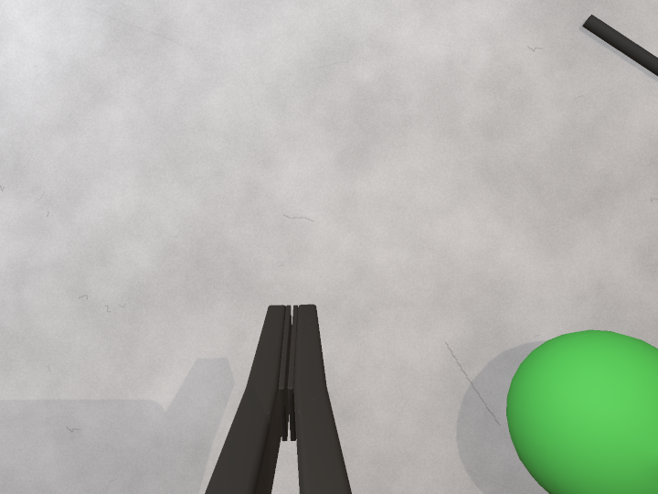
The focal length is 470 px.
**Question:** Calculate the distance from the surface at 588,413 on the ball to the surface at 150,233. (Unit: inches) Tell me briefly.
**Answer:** About 7.6 in, straight-line.

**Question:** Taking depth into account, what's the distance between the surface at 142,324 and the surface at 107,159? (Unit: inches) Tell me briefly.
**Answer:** Estimated: 3.2 in.

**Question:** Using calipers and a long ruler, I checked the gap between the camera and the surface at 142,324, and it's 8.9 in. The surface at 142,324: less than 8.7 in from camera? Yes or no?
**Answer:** No.

